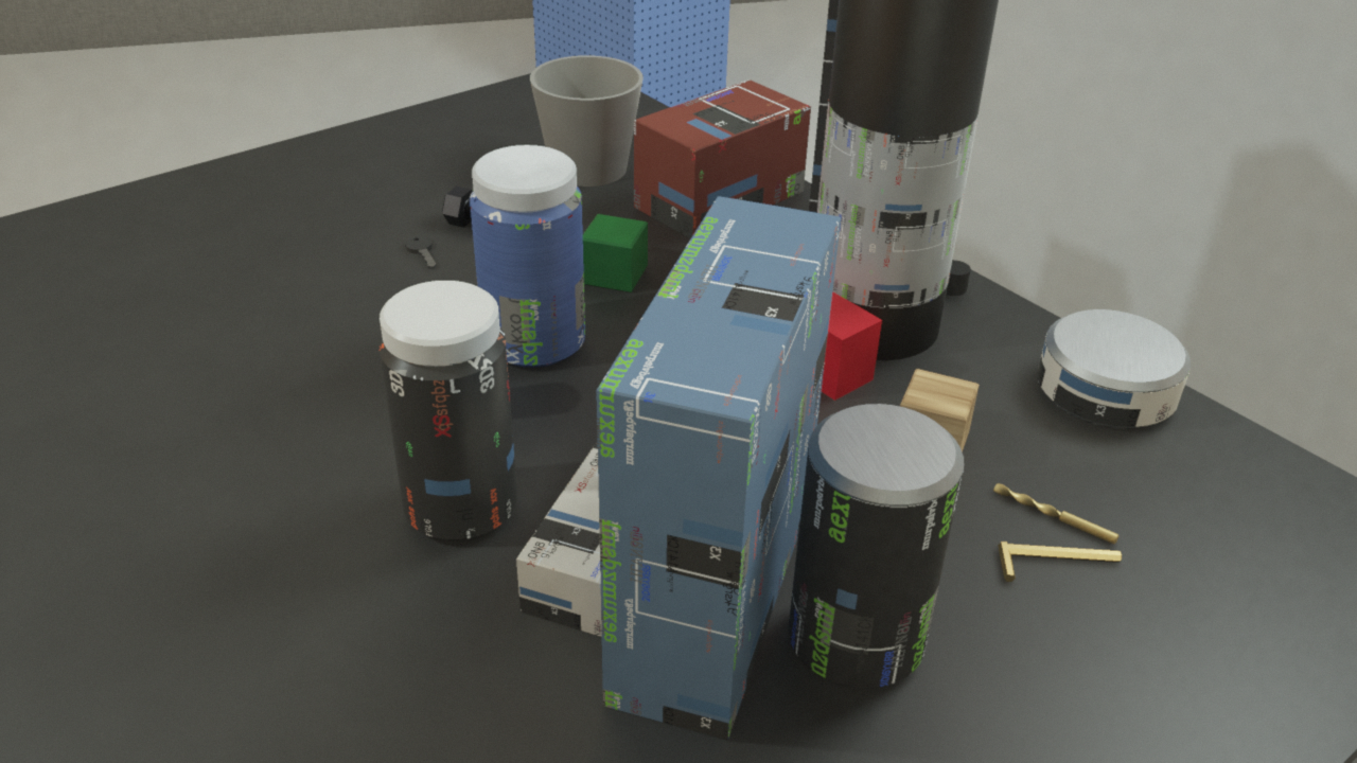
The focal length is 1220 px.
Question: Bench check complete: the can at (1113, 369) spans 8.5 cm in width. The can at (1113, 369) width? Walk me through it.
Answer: Physical span = 8.5 cm (from the question)
No estimate is needed, so the answer is 8.5 cm.
